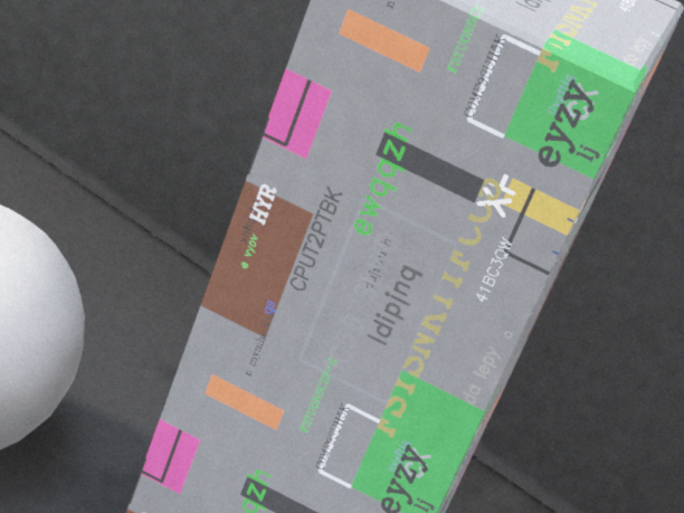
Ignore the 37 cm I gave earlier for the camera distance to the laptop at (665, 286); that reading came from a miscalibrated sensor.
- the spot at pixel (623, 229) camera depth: 42 cm
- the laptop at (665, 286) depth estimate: 42 cm
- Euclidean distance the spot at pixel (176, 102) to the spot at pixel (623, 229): 13 cm
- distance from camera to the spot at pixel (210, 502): 34 cm
